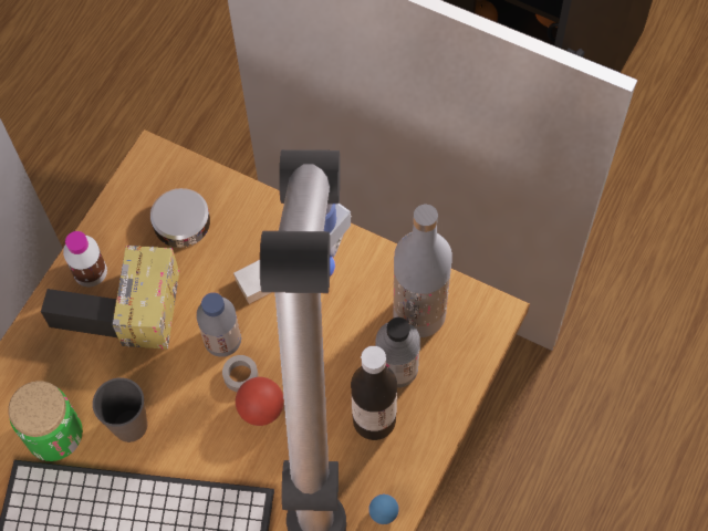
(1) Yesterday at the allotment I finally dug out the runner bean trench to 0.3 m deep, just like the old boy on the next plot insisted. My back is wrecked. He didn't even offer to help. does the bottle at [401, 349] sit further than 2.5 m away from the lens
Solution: no
